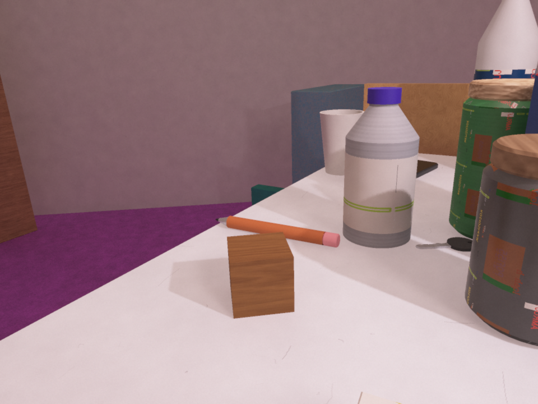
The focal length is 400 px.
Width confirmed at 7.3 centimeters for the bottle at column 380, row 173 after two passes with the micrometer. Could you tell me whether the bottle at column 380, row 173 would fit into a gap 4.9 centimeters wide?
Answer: no
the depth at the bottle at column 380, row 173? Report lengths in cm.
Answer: roughly 40.3 centimeters
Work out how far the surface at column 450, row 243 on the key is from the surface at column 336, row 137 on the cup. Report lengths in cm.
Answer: roughly 30.2 centimeters
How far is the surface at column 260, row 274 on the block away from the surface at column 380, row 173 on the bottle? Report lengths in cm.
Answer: roughly 17.2 centimeters
